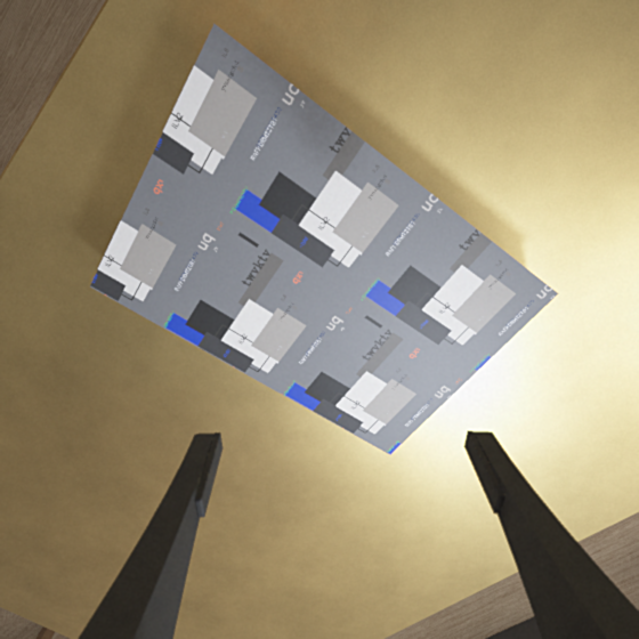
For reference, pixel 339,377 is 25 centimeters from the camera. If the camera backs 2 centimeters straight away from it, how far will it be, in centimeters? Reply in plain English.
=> That comes to 27 centimeters.
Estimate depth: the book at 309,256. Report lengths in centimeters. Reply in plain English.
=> It's 21.6 centimeters away.
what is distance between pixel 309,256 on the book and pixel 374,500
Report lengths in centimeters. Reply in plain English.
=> Straight line: 23.2 centimeters.
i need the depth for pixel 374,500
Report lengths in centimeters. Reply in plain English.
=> 34.5 centimeters from the camera.
